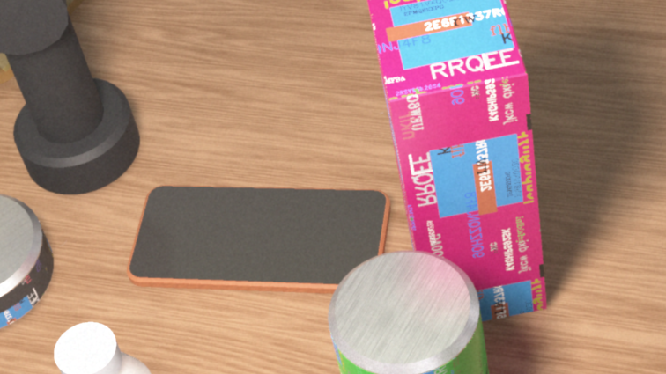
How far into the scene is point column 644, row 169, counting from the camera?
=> about 97.3cm
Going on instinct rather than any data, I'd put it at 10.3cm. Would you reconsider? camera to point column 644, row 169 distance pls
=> about 97.3cm
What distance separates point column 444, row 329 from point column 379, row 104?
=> about 27.5cm
